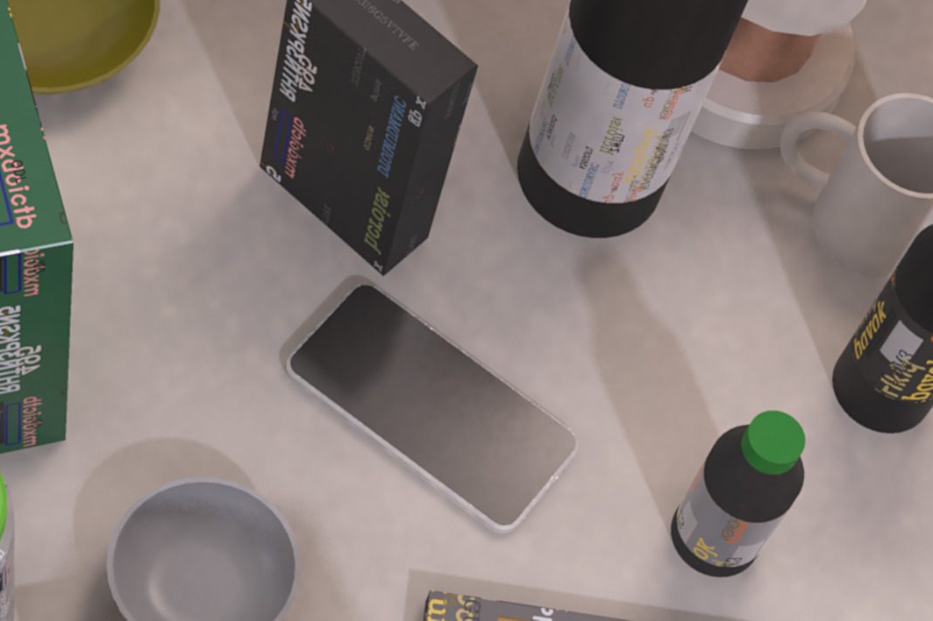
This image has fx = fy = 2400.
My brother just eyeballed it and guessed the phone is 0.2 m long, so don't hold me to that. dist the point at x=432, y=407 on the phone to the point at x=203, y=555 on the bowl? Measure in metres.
0.15 m
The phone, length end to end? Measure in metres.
0.16 m
